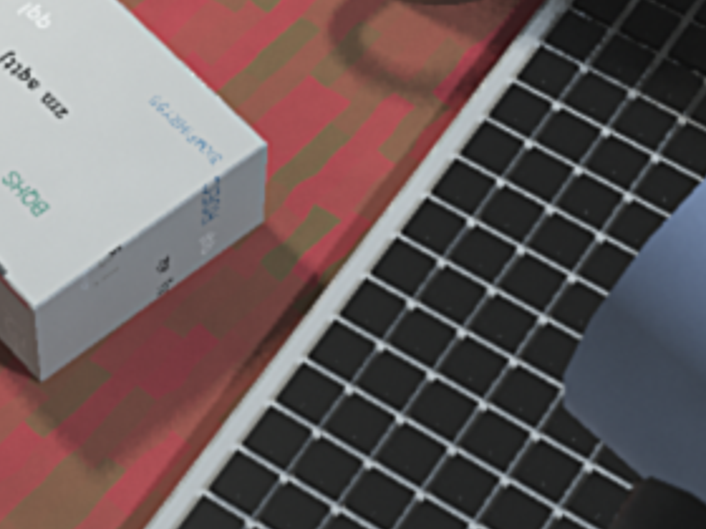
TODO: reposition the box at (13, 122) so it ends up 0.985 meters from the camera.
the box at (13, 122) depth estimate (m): 0.764
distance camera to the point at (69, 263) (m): 0.738
